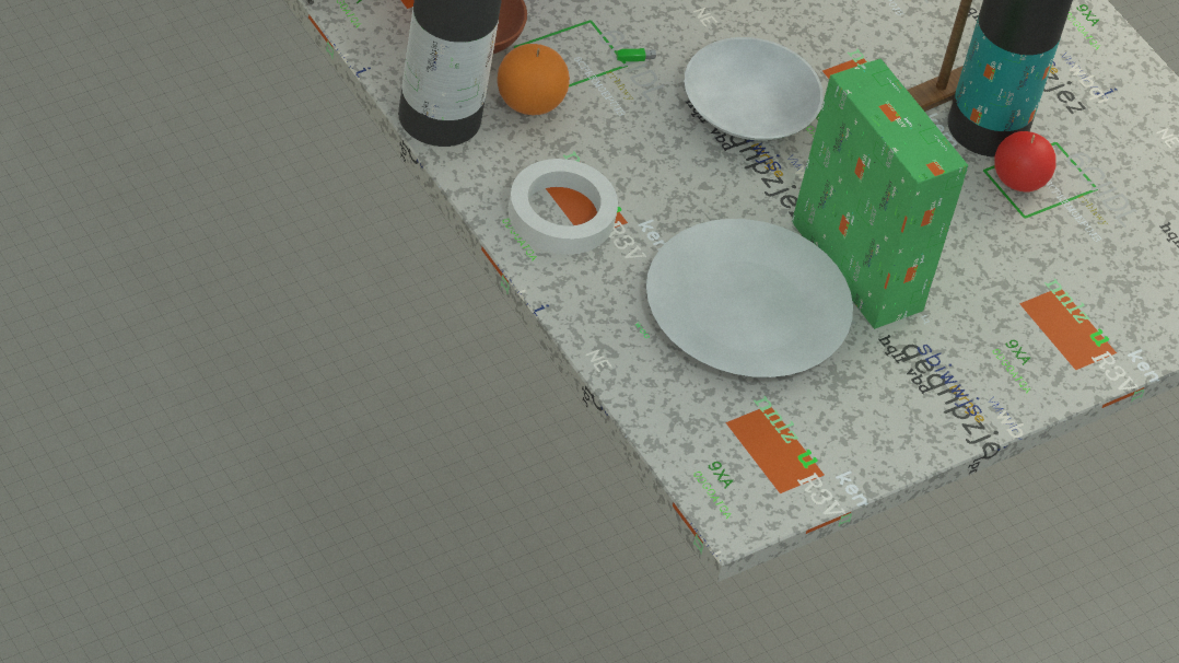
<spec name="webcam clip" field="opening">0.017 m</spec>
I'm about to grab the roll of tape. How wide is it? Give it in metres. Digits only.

0.11

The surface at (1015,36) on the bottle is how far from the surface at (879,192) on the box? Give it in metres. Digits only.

0.27

